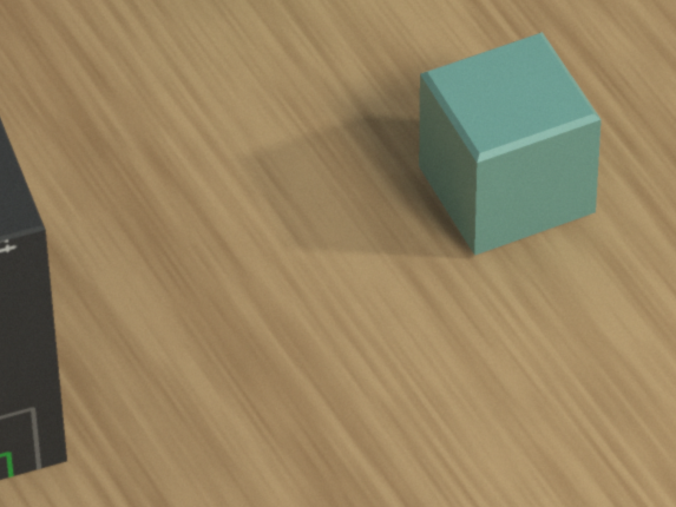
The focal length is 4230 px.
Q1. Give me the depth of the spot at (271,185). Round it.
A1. Around 103cm.

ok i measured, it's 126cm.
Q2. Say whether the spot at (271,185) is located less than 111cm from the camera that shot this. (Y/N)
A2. N

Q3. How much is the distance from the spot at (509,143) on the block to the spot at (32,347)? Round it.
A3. I get 16cm.

